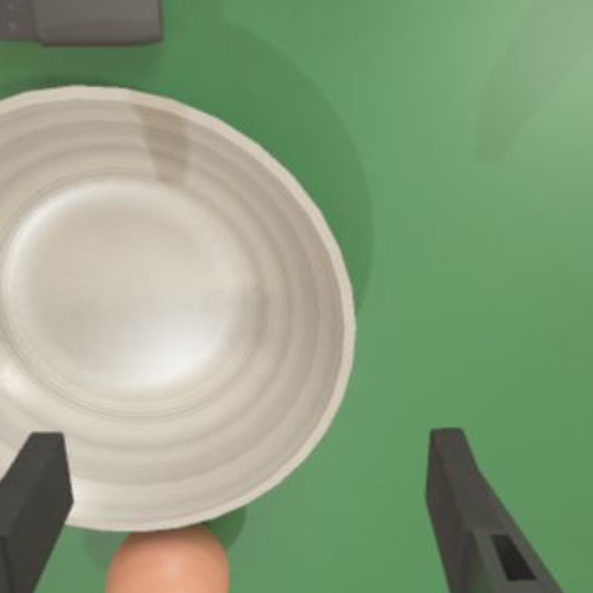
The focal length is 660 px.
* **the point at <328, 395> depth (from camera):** 19.2 cm
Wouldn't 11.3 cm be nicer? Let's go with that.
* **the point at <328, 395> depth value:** 19.2 cm
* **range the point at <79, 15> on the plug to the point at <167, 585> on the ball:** 16.5 cm
